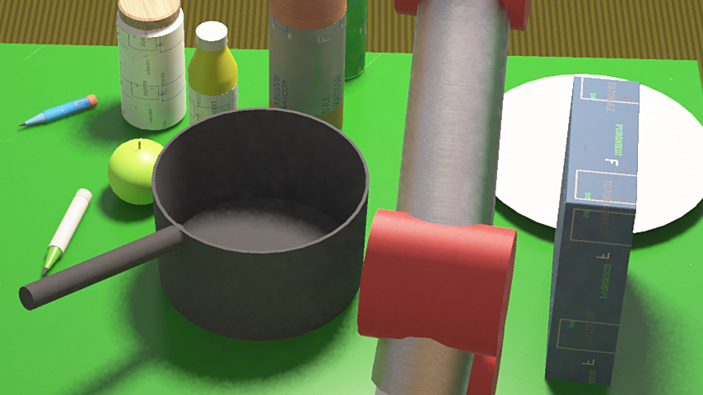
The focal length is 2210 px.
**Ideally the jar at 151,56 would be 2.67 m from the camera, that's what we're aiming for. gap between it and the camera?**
2.17 m

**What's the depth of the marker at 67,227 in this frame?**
2.11 m

